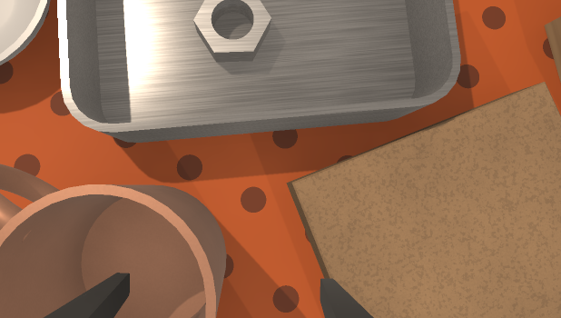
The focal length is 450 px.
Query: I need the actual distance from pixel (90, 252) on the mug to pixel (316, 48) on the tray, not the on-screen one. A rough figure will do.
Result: 0.15 m
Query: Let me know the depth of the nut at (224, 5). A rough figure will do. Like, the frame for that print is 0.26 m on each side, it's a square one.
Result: 0.21 m
